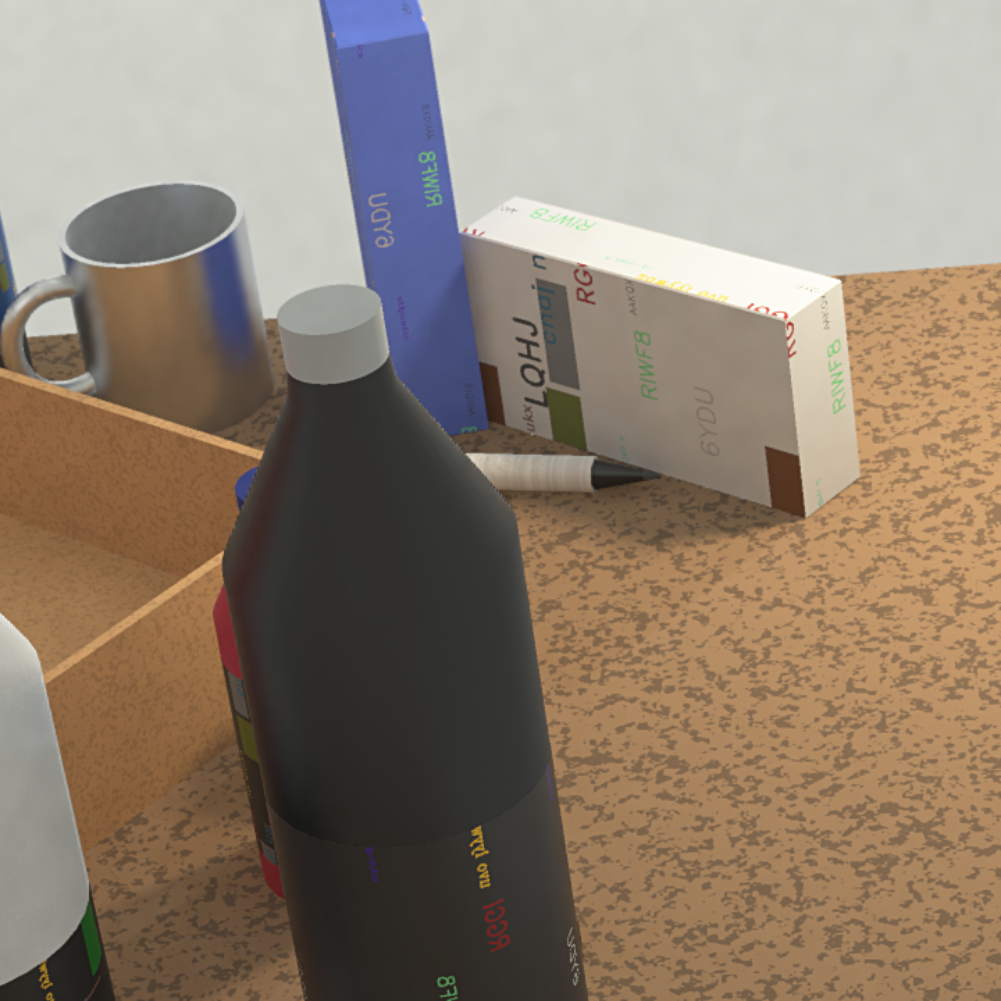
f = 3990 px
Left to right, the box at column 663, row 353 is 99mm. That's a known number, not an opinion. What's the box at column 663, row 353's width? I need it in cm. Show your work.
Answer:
True size ≈ 9.9 cm (as stated)
No estimate is needed, so the answer is 9.9 cm.
